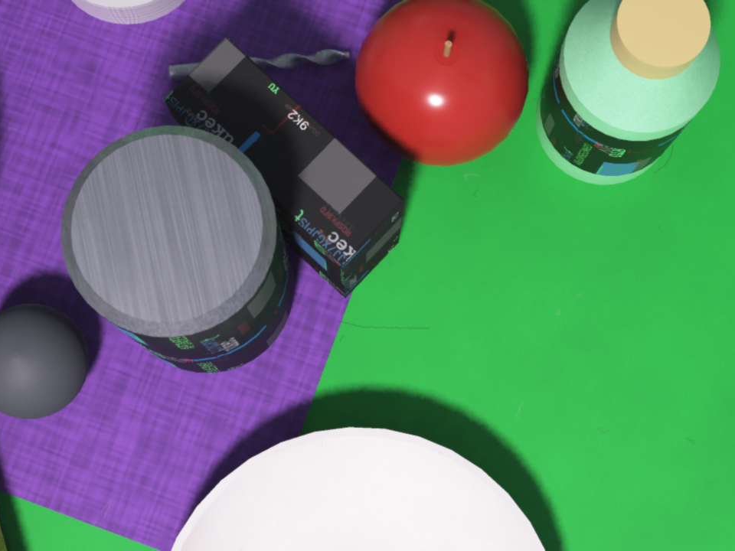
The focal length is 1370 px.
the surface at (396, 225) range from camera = 0.495m.
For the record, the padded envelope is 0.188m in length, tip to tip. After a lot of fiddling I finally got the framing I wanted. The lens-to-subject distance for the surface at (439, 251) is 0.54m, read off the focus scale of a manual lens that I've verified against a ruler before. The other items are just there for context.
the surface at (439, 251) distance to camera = 0.54m.
